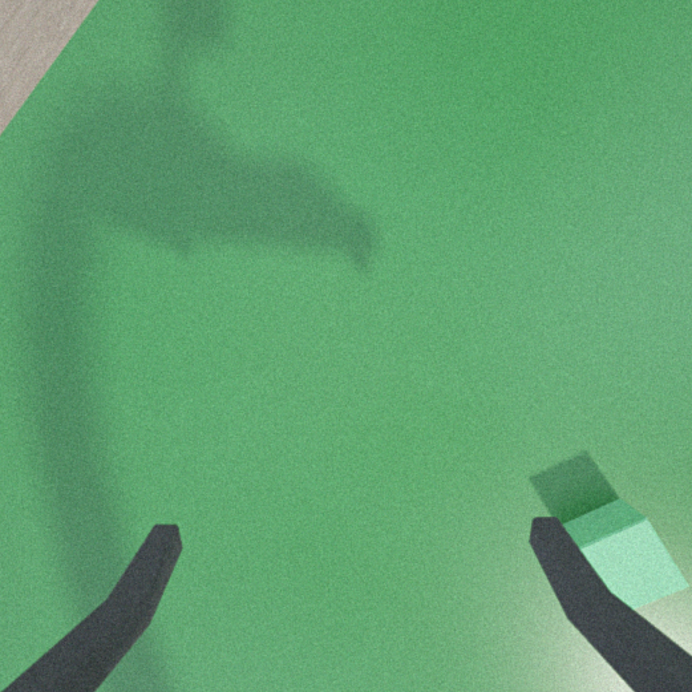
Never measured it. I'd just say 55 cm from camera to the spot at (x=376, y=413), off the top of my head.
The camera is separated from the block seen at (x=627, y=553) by 20 cm.
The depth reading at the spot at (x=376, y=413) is 26 cm.
